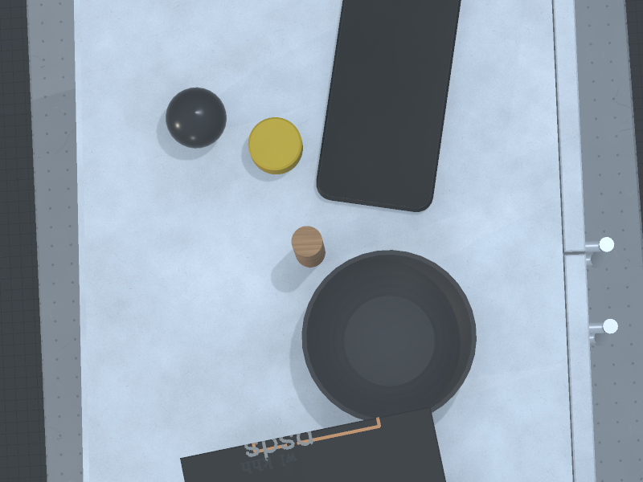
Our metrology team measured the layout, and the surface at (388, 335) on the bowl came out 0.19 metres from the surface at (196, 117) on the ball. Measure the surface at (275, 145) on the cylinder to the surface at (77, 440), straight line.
0.6 metres
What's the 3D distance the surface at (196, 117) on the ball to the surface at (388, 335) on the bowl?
0.19 metres
